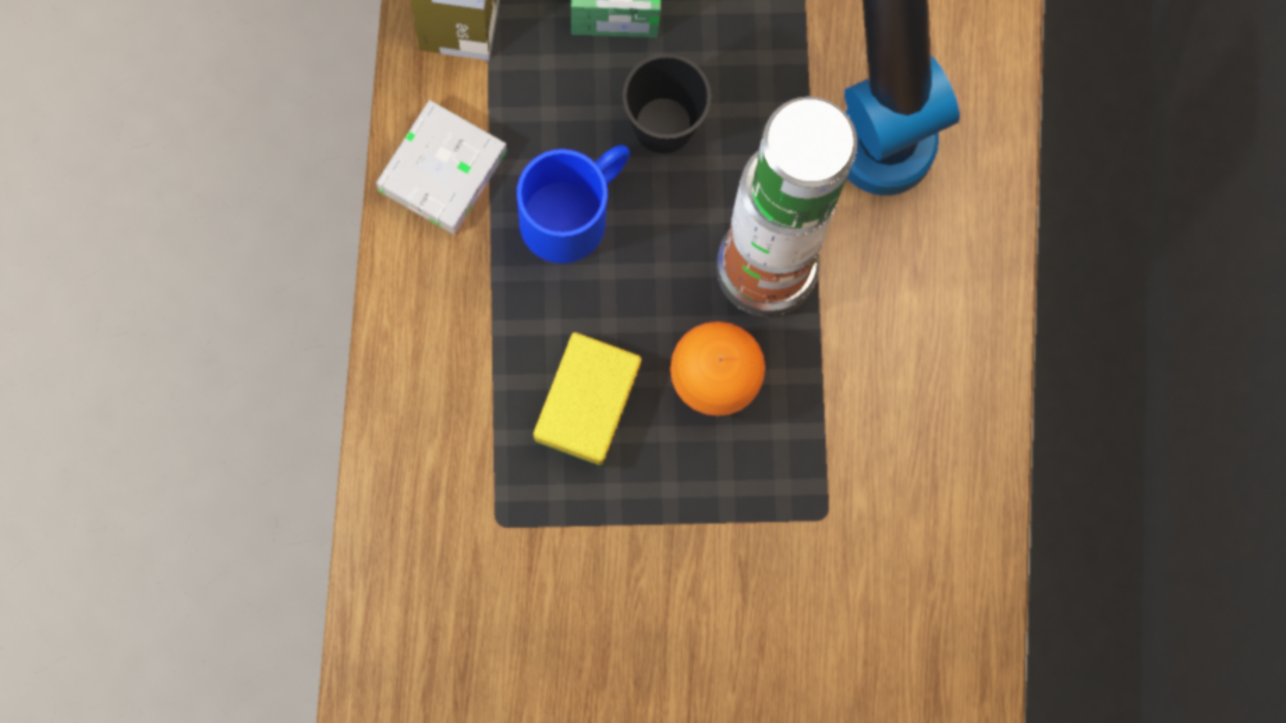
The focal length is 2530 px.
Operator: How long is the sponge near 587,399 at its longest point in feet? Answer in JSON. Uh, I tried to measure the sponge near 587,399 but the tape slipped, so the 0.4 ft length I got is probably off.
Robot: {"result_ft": 0.3}
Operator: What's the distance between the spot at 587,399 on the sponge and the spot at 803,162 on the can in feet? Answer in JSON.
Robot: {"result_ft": 1.3}
